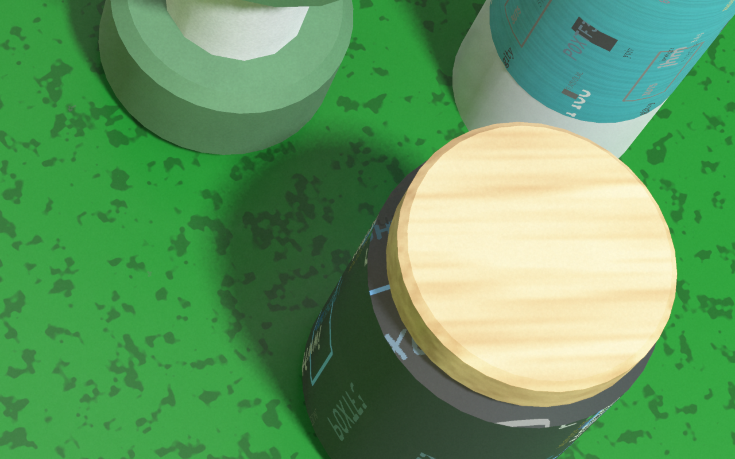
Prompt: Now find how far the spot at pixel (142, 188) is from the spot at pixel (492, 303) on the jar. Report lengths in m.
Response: The distance is about 0.144m.

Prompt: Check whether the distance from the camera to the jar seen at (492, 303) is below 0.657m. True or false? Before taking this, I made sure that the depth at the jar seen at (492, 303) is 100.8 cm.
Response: false

